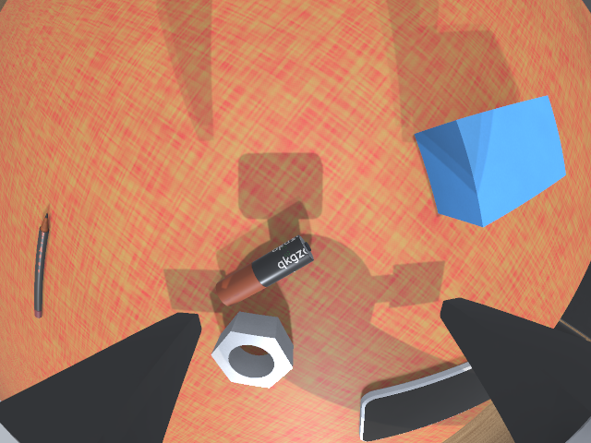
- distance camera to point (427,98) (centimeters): 11
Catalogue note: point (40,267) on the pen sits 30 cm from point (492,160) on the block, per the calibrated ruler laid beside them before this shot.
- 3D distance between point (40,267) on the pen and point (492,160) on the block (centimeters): 30
